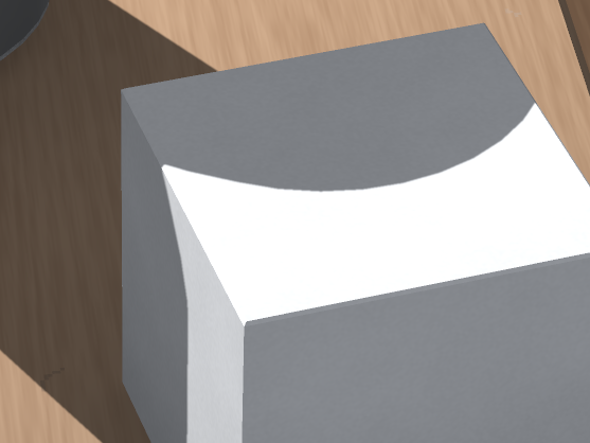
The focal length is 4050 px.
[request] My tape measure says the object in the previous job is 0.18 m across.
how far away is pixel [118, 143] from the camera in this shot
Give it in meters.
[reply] roughly 0.668 m
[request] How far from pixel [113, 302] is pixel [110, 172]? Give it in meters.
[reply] roughly 0.034 m
